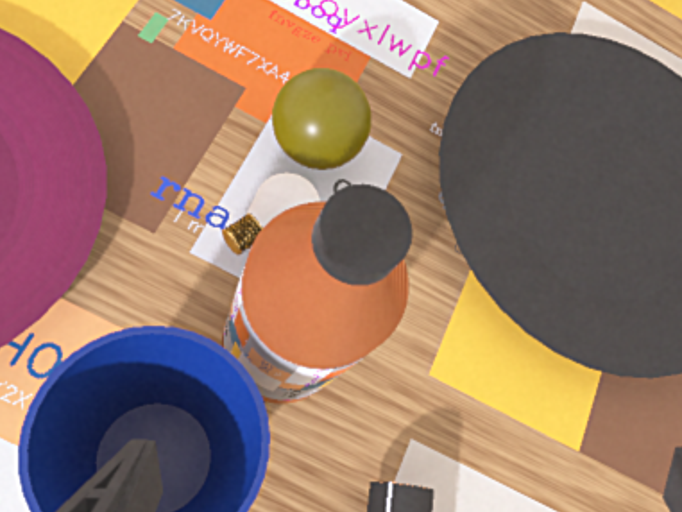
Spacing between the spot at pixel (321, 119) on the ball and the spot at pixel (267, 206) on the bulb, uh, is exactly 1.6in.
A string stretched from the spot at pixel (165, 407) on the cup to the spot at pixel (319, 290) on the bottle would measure 4.6in.
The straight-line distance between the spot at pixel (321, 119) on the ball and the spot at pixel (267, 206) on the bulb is 1.6in.
